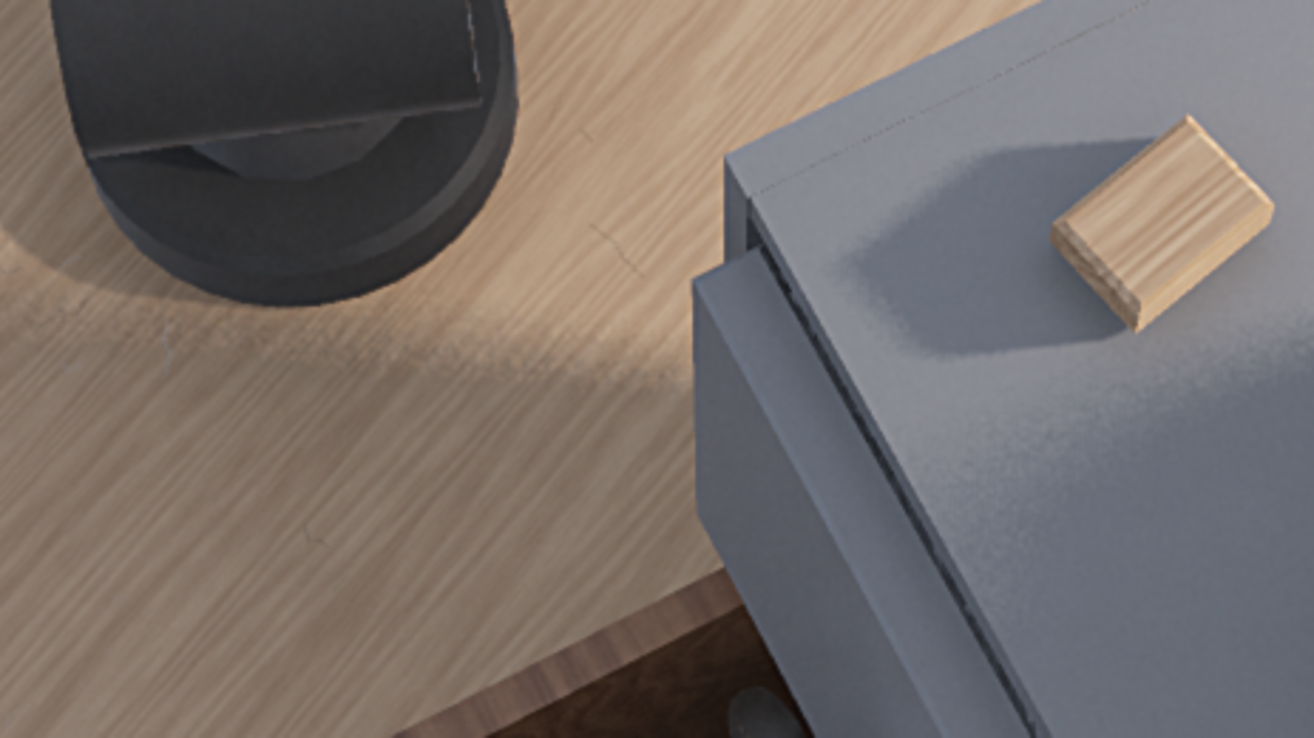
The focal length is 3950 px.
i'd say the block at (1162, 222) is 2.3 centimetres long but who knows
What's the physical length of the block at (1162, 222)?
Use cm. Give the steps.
Depth ≈ 57.9 cm
Edges: (1088, 283), (1232, 163)
Apparent span = √((1232 - 1088)² + (283 - 163)²) = 187 px
True span = depth · apparent span / focal length = 57.9 · 187 / 3950 = 2.7 cm
